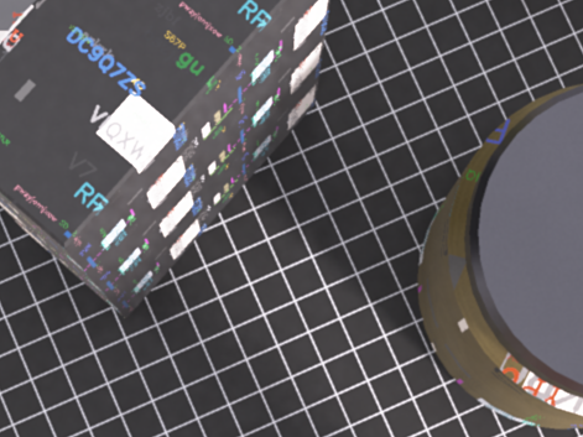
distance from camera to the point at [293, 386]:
549 millimetres
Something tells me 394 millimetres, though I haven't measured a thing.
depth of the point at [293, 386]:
549 millimetres
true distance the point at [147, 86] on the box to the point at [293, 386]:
186 millimetres
